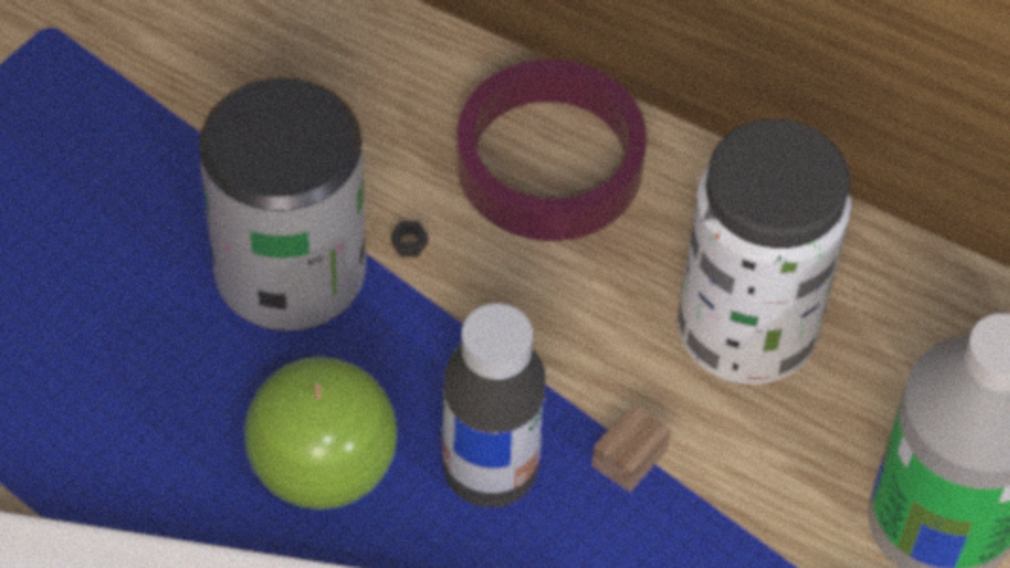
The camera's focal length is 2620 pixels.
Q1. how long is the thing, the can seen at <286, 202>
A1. I'd put the can seen at <286, 202> at 4.9in.

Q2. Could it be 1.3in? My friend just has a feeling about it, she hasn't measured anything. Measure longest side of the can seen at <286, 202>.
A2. I'd put the can seen at <286, 202> at 4.9in.

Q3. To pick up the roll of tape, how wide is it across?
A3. Maybe 3.6in.

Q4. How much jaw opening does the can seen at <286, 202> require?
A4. That'd be about 2.9in.

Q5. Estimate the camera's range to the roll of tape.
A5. Roughly 52in from the viewpoint.

